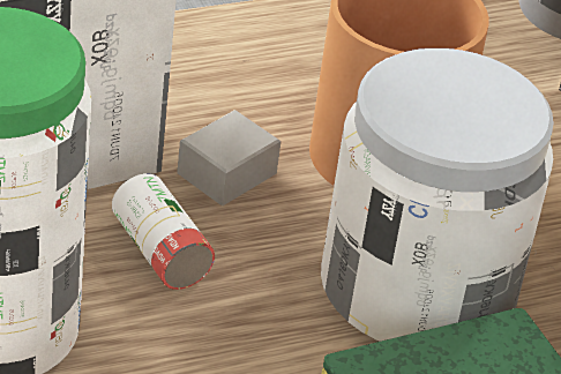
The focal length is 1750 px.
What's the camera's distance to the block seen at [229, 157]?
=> 0.801m
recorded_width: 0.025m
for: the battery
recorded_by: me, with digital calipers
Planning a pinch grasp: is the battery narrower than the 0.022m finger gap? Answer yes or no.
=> no
